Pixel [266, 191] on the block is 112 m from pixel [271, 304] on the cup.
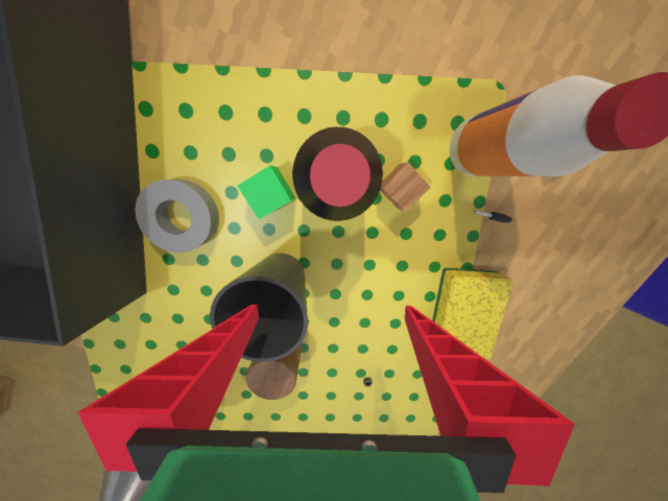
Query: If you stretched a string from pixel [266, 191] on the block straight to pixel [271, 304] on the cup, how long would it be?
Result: 112 m can't be right. It looks like about 112 mm.
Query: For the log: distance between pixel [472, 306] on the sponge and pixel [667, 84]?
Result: 194 mm
